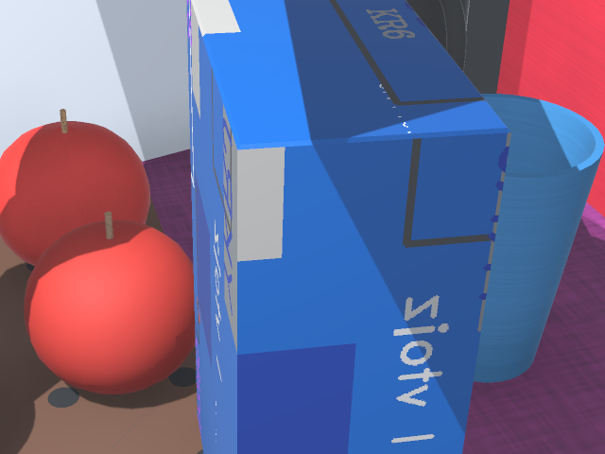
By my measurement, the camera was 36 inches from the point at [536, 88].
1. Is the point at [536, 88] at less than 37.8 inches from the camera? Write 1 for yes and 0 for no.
1
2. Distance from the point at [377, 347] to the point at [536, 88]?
Approx. 28.4 inches.
